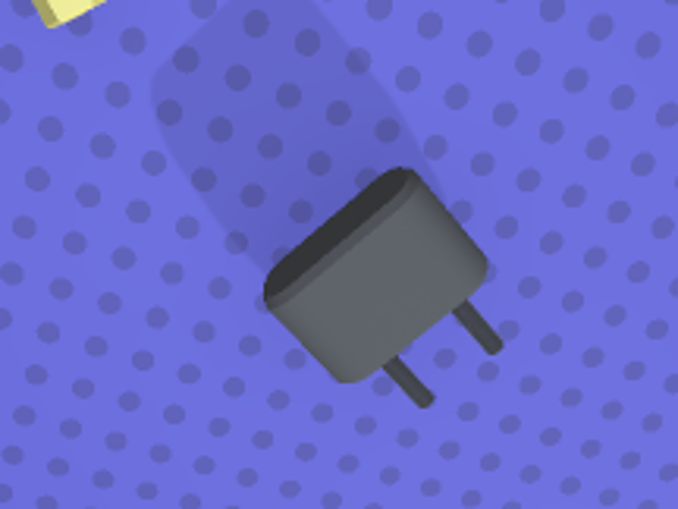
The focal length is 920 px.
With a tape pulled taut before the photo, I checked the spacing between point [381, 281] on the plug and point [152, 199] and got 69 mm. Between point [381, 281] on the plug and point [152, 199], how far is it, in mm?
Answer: 69 mm
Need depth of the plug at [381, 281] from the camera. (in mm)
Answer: Approx. 247 mm
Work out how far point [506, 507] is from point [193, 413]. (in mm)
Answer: Approx. 110 mm
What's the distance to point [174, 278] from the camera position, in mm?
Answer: Approx. 267 mm
